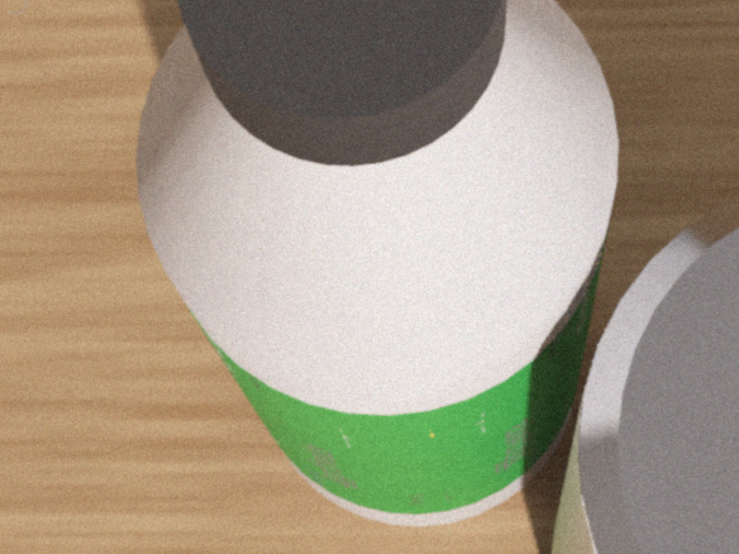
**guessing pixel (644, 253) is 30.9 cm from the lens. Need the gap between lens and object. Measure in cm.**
about 33 cm

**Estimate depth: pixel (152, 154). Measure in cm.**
about 20.9 cm

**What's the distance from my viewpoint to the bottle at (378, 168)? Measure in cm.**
about 18 cm

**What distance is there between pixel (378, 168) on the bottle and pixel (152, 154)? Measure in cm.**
about 3.9 cm

